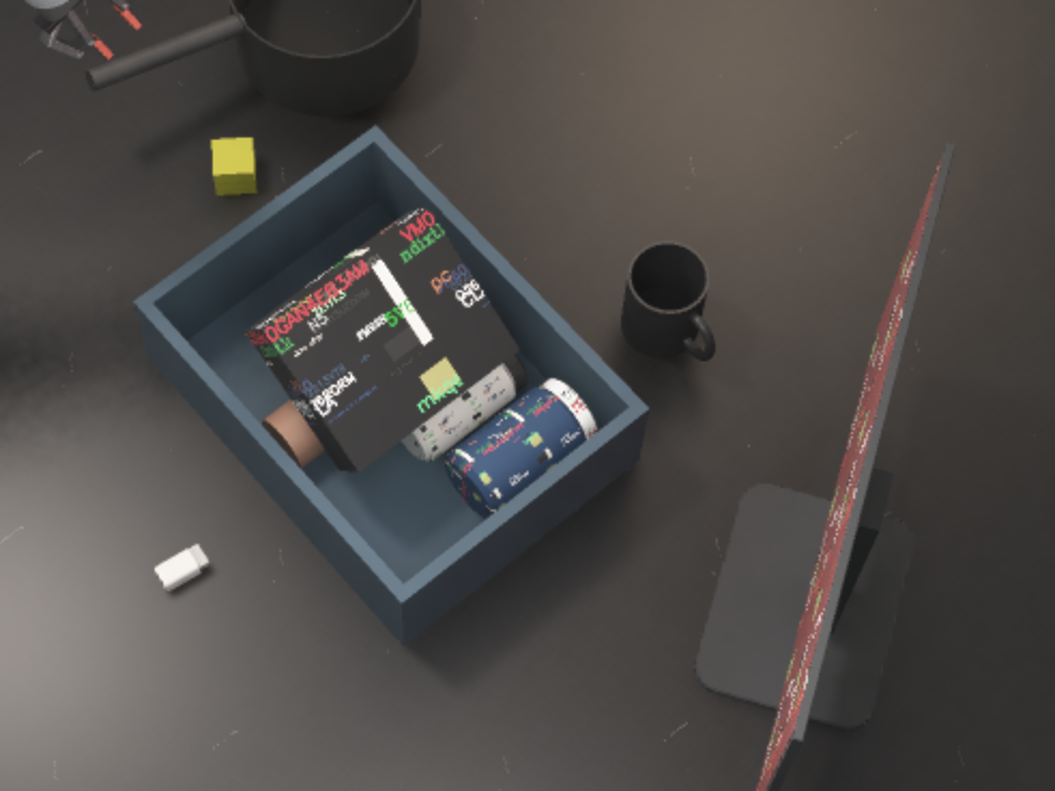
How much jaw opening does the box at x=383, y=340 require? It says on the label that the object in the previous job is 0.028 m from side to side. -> 0.2 m
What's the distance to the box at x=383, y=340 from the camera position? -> 2.23 m
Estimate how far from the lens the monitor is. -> 2.31 m
